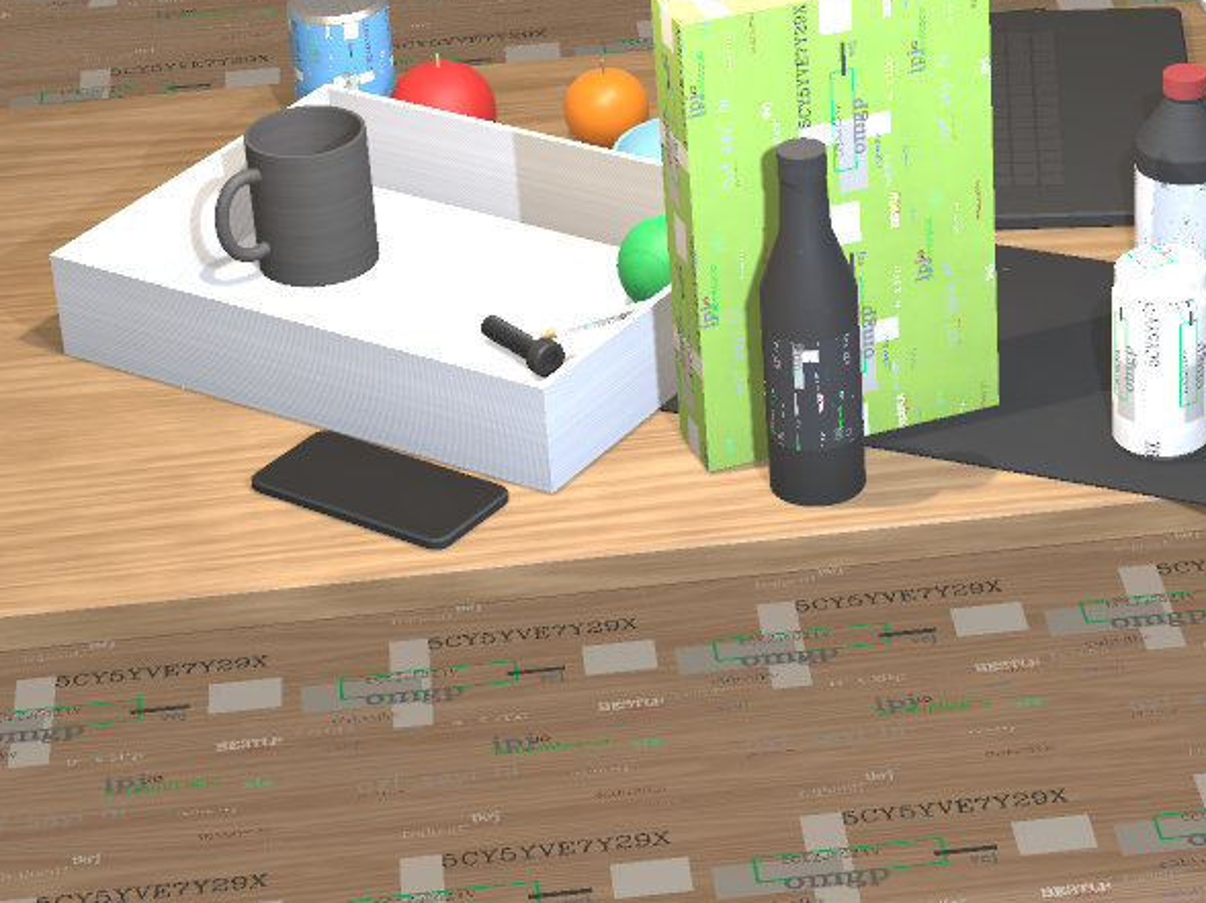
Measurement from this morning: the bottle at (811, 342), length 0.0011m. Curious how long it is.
About 0.24m, going by the photo. Is 0.0011m a typo?
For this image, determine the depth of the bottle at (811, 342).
2.36m
